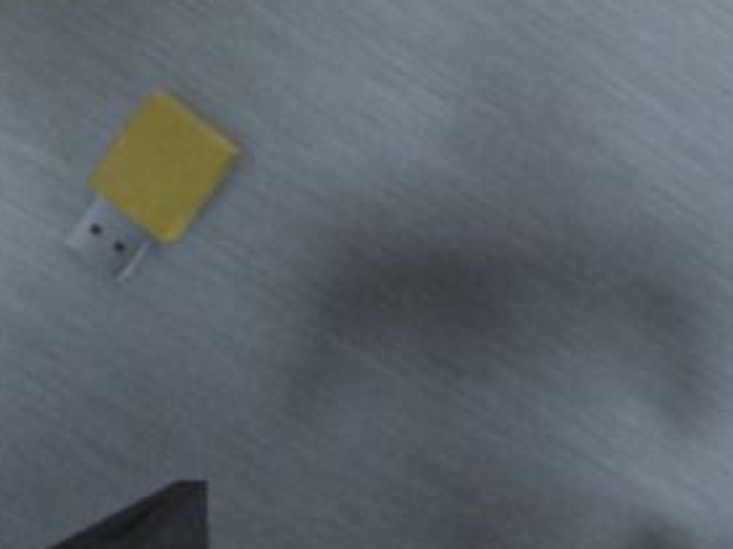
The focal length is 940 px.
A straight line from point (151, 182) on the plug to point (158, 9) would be 3.2 centimeters long.
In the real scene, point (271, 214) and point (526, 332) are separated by 5.4 centimeters, point to point.
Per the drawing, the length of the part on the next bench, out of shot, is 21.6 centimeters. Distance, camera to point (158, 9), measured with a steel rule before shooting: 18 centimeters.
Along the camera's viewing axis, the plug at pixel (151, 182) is 17.9 centimeters out.
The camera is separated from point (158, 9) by 18 centimeters.
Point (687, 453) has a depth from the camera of 18 centimeters.
